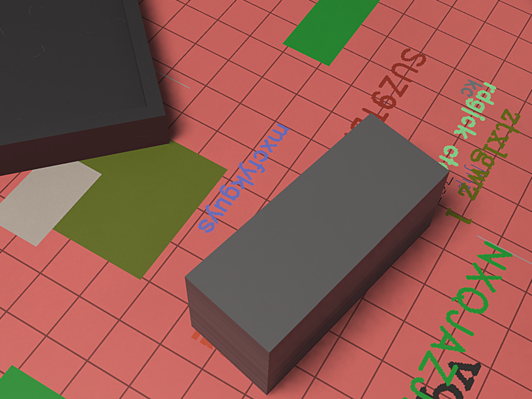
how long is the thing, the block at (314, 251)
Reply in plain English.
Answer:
Along its longest axis, the block at (314, 251) measures 7 centimetres.
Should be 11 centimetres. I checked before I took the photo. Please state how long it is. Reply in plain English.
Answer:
Along its longest axis, the block at (314, 251) measures 11 centimetres.
